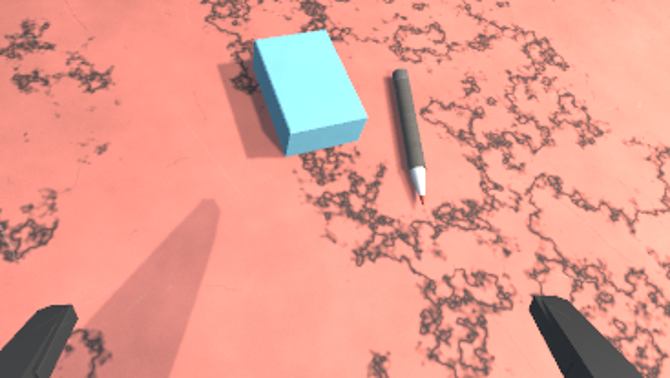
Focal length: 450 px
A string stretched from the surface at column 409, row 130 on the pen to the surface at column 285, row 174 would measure 8.1 cm.
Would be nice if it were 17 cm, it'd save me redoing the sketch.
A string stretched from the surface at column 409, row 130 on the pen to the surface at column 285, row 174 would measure 8.1 cm.
